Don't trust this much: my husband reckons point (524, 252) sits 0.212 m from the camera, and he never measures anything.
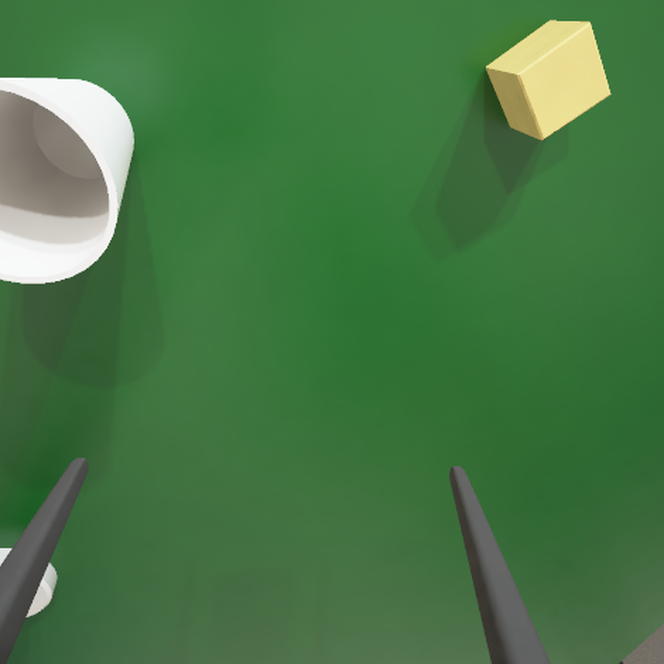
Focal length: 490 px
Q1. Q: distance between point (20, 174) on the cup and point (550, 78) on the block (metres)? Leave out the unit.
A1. 0.277

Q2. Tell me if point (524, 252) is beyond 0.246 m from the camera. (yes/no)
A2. yes

